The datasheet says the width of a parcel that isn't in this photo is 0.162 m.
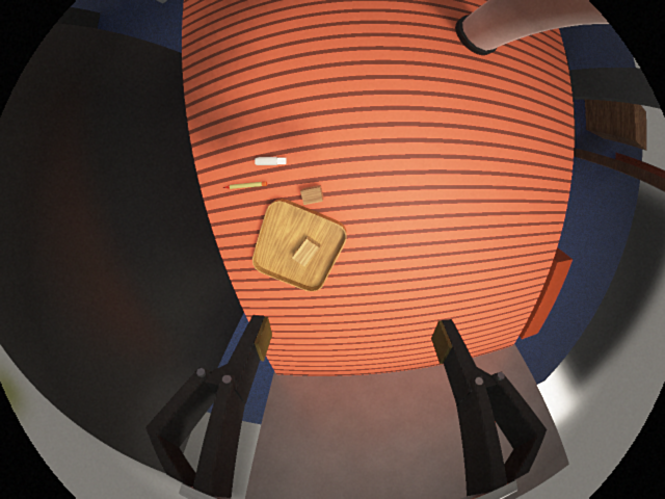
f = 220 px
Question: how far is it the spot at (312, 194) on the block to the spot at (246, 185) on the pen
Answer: 0.129 m

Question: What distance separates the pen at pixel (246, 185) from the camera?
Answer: Roughly 0.385 m from the viewpoint.

